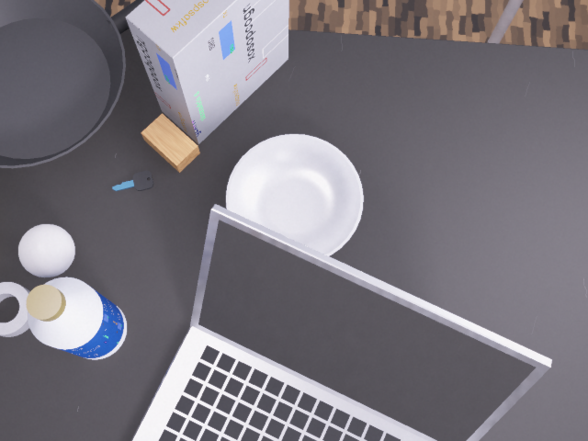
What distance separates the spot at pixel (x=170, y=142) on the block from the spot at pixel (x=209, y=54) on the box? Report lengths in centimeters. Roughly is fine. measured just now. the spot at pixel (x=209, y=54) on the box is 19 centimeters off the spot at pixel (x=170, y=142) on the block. 19
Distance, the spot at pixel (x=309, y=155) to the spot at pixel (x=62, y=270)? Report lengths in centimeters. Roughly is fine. 38
